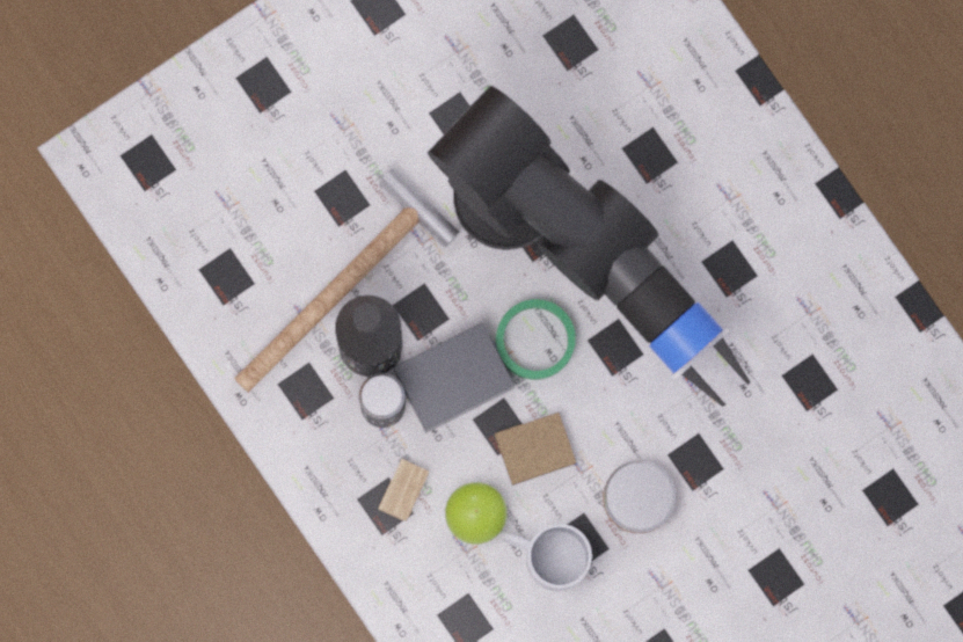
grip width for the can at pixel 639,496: 0.08 m
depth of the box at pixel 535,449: 4.73 m
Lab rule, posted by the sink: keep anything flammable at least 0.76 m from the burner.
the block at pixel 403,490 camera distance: 4.72 m
